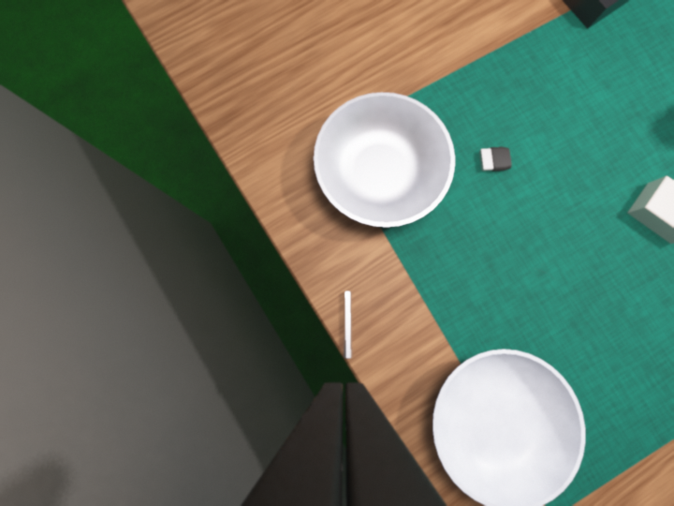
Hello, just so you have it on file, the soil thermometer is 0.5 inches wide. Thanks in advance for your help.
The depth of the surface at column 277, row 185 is 13.8 inches.
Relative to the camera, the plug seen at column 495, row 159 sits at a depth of 13.6 inches.
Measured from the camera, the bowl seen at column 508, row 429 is 12.4 inches away.
